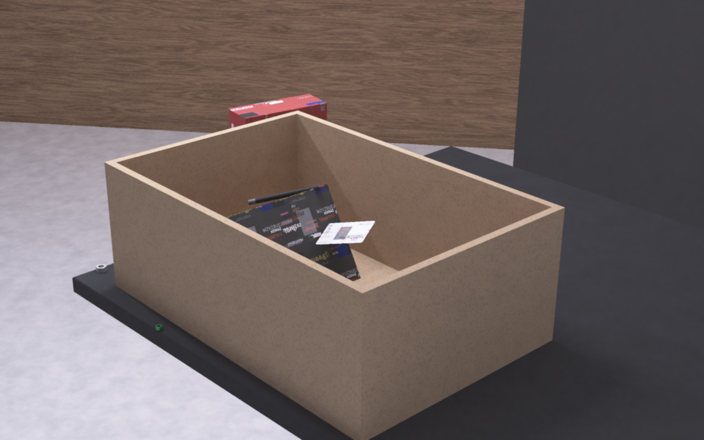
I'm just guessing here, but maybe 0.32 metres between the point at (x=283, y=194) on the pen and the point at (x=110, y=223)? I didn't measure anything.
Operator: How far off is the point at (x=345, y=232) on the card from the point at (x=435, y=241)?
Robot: 0.16 metres
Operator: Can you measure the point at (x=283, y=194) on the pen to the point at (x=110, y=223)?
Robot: 0.29 metres
